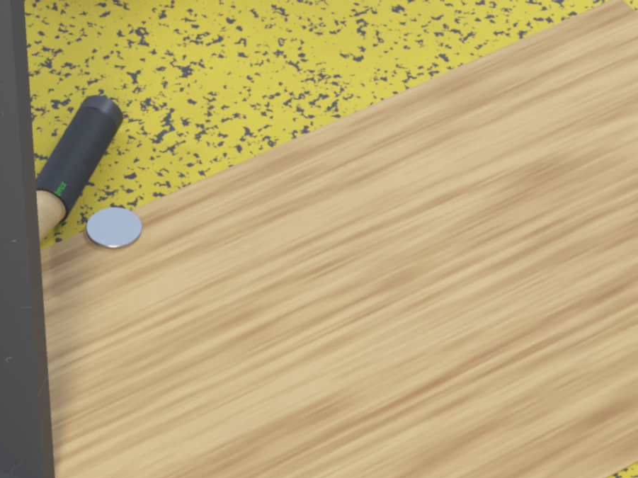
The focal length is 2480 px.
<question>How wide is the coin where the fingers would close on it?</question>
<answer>My estimate is 0.021 m.</answer>
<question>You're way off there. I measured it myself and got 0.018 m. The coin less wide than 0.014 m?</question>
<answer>no</answer>
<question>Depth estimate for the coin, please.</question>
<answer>It's 0.808 m away.</answer>
